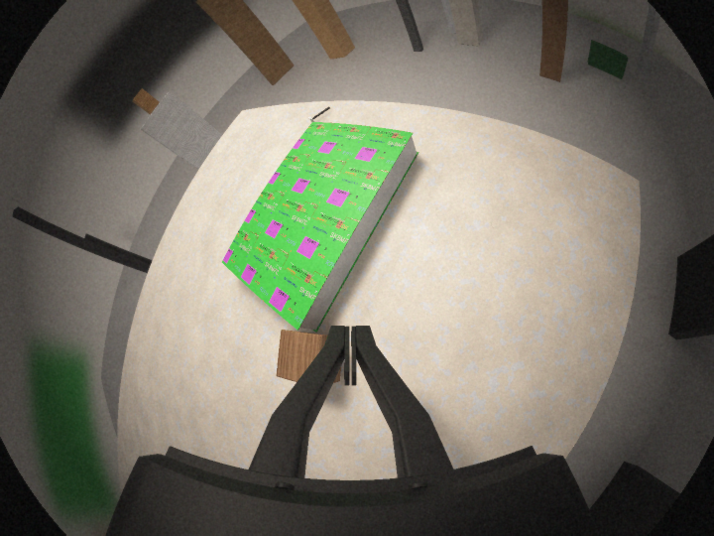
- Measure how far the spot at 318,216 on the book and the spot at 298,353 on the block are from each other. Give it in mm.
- ~131 mm
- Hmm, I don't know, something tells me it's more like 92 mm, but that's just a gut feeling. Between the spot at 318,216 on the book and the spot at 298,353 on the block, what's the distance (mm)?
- ~131 mm
